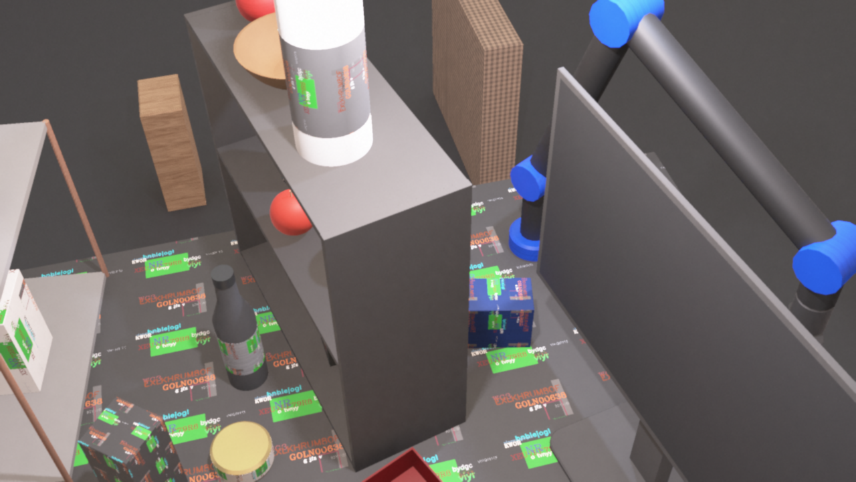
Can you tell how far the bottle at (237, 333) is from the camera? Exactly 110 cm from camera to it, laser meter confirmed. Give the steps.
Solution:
Distance ≈ 110.0 cm, as given
No estimate is needed, so the answer is 110.0 cm.
